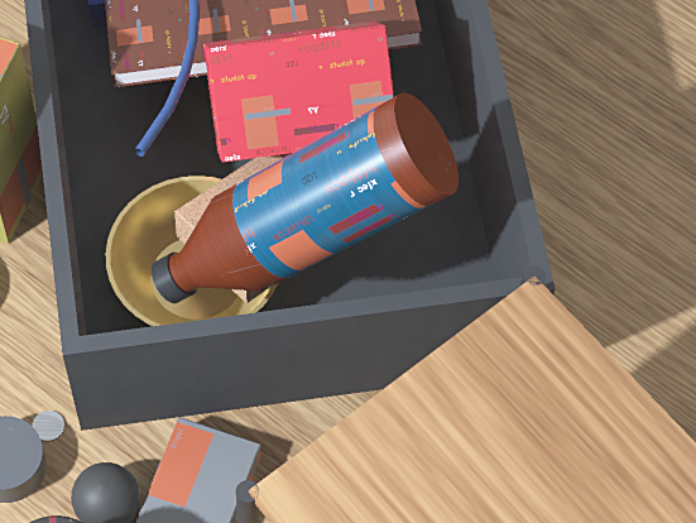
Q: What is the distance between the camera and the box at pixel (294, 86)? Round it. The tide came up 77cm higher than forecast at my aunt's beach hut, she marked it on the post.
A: The distance from the camera to the box at pixel (294, 86) is 119cm.
